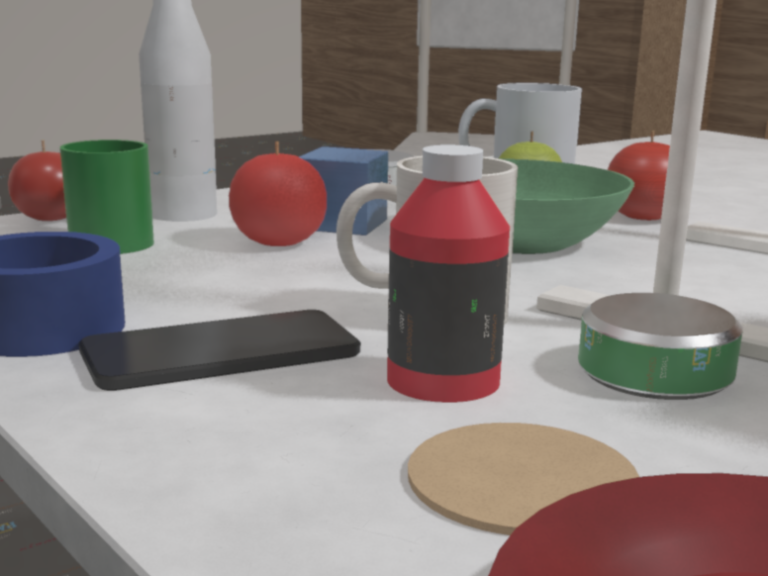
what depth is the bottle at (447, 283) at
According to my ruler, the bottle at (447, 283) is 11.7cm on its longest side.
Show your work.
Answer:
True size = 11.7 cm (your figure)
Endpoints: (445, 402), (451, 146)
Size in the image = sqrt((451 - 445)^2 + (402 - 146)^2) = 256 px
Focal length: about 1010 px
Depth = focal length * true size / size in the image = 1010 * 11.7 / 256 = 46.2 cm
